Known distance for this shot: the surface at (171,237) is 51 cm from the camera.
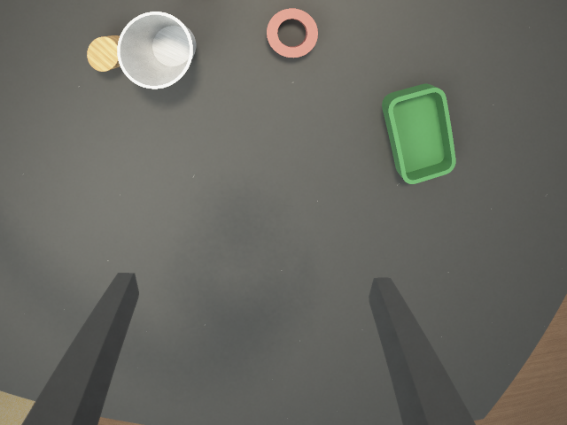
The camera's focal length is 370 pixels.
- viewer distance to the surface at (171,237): 51 cm
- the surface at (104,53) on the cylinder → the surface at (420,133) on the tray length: 38.9 cm
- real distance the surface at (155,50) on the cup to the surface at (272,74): 14 cm
